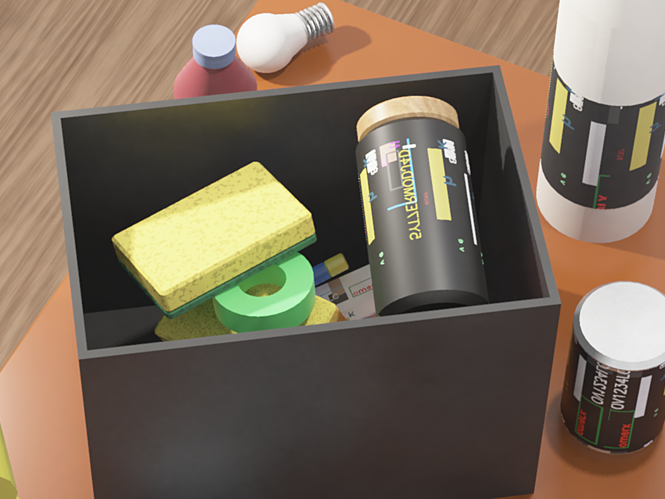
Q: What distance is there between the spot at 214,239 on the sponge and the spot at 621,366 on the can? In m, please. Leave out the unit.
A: 0.28
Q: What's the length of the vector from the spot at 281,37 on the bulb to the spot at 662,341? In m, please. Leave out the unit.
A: 0.43
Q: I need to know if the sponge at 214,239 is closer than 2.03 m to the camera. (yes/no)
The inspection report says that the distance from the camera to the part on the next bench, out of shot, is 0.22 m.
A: yes
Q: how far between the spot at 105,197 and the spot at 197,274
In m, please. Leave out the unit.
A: 0.14
